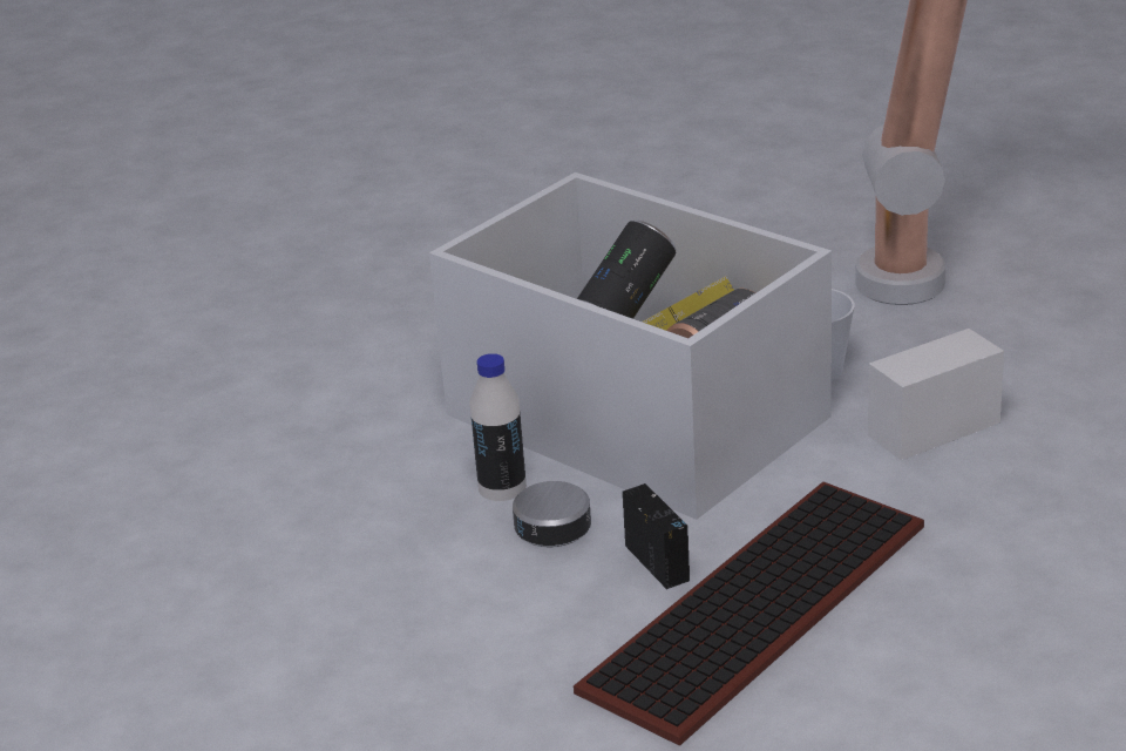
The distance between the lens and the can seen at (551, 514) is 2.2 m.
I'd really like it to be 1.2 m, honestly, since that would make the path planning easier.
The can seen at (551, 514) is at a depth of 2.2 m.
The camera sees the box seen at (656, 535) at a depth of 2.1 m.
